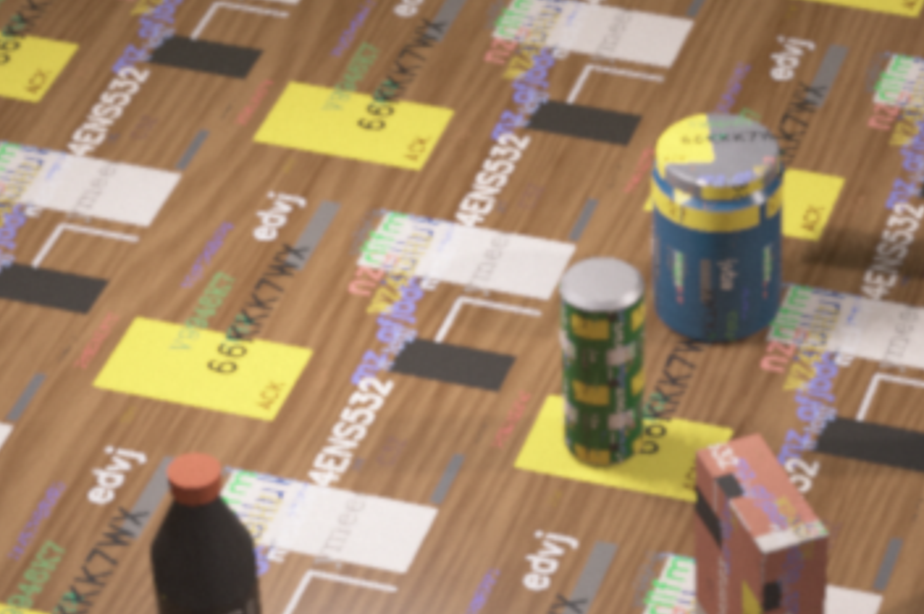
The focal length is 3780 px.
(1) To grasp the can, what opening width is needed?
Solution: Width-wise, the can comes in at 0.05 meters.
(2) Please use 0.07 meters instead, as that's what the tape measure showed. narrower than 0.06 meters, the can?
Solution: No
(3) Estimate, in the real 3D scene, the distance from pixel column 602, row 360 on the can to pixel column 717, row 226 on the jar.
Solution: The 3D distance between pixel column 602, row 360 on the can and pixel column 717, row 226 on the jar comes to 0.2 meters.
